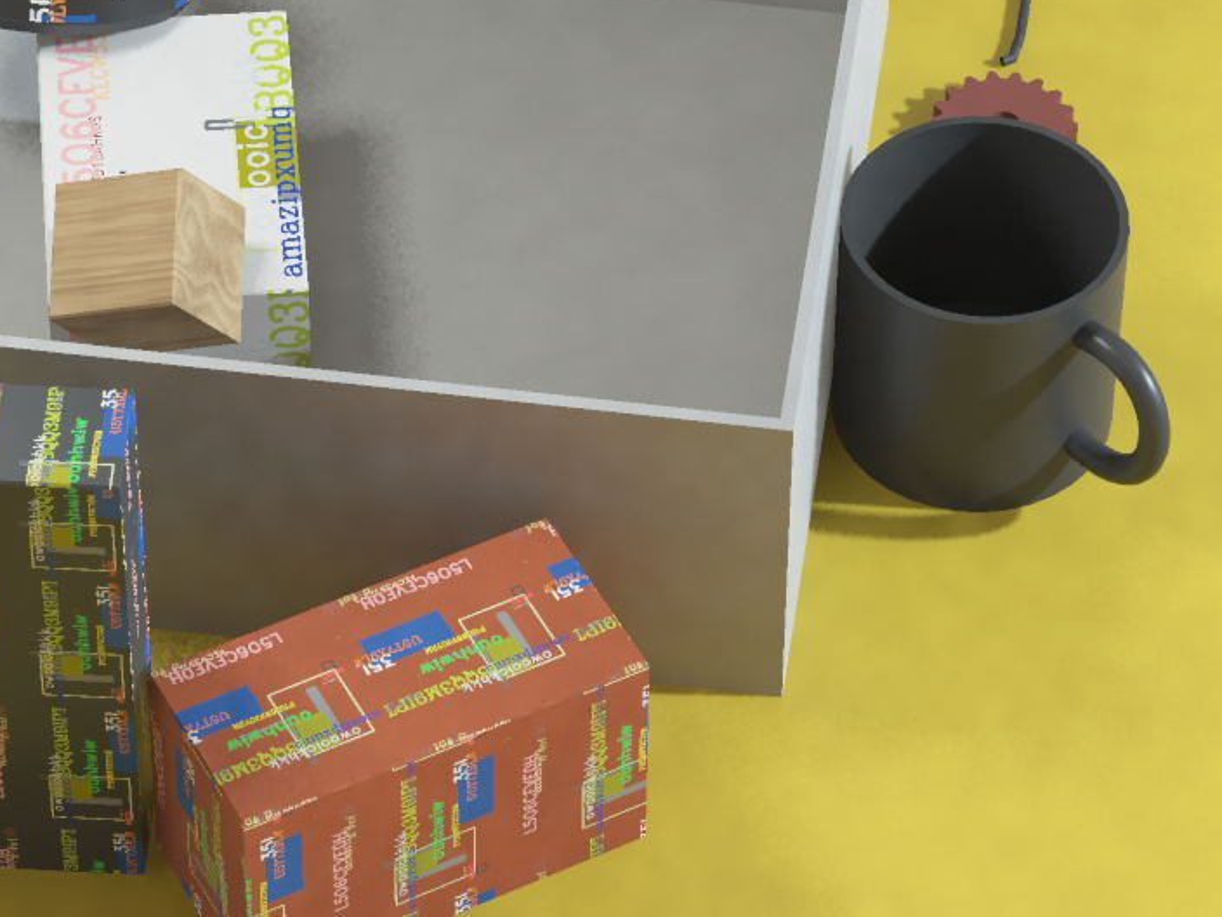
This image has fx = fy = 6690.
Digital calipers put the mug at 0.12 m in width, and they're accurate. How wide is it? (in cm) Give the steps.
Actual span ≈ 12.0 cm, as given
There's nothing to calculate: the width is 12.0 cm.
